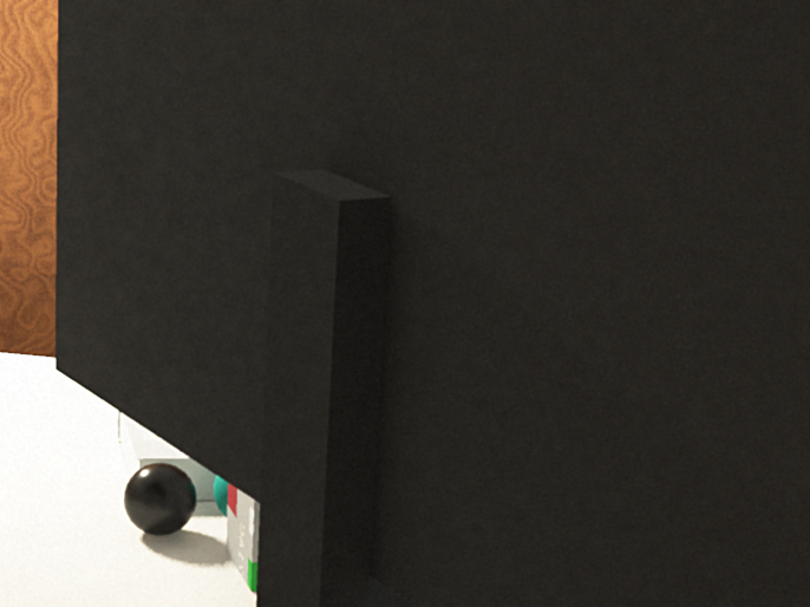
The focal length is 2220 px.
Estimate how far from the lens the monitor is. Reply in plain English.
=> The camera is separated from the monitor by 0.883 metres.
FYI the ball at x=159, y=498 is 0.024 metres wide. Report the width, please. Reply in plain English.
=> In reality, the ball at x=159, y=498 is 0.024 metres wide.
